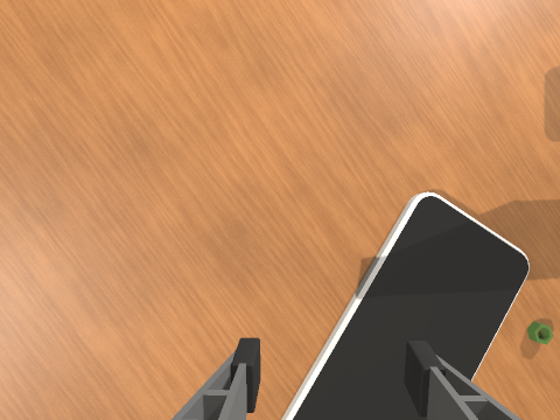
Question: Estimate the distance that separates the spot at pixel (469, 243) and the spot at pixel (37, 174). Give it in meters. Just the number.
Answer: 0.203

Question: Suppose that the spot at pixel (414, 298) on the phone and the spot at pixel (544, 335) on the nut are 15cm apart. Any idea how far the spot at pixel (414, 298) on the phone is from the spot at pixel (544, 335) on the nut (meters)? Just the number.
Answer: 0.15

